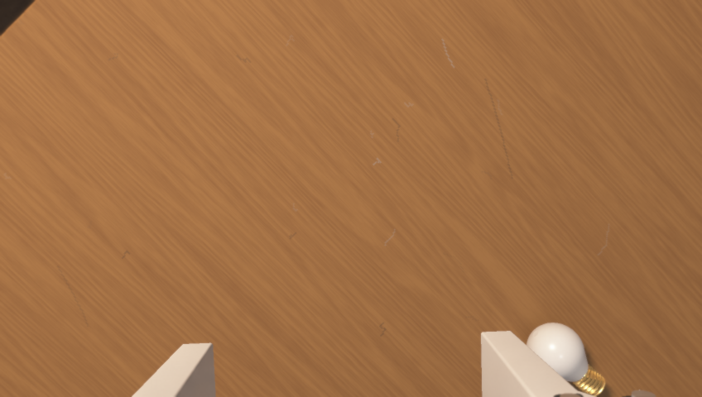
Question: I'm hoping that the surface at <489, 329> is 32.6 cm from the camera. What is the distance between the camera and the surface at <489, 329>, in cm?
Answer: The depth of the surface at <489, 329> is 26.8 cm.

